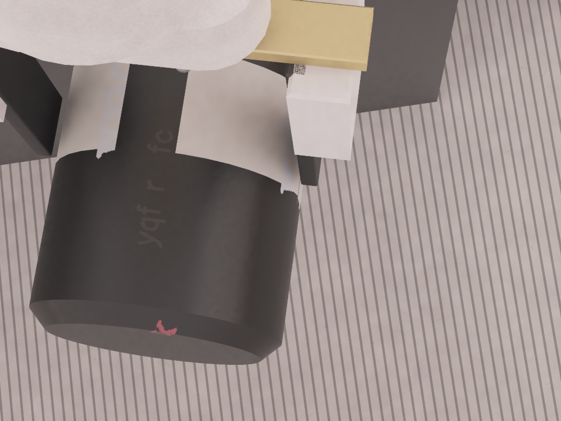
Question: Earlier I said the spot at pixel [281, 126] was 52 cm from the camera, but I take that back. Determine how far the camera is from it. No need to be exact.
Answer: ~38 cm

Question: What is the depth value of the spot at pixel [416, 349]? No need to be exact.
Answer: ~128 cm

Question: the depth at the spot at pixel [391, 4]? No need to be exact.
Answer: ~100 cm

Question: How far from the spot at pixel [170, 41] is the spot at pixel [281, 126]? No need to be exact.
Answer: ~12 cm

